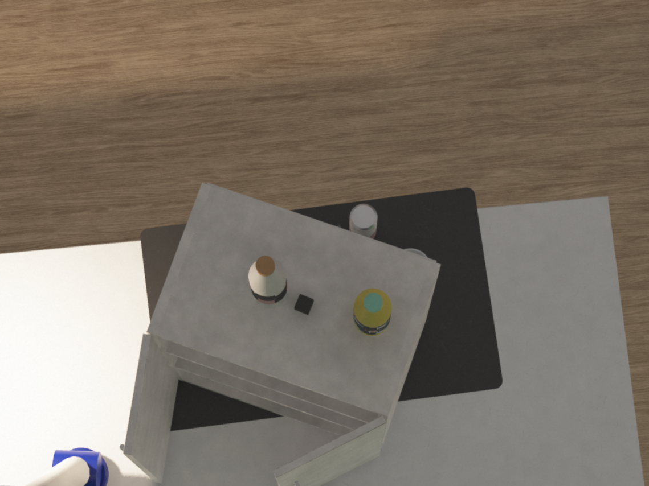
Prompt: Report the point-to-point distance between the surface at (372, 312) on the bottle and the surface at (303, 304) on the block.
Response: About 0.6ft.

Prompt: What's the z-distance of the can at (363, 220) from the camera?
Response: About 12.7ft.

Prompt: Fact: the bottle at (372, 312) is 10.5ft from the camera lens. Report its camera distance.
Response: 10.5ft.

